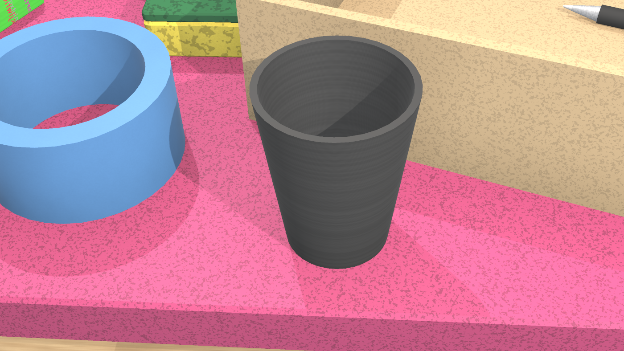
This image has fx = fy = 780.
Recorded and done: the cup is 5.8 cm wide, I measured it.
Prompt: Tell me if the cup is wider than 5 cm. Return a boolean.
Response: true

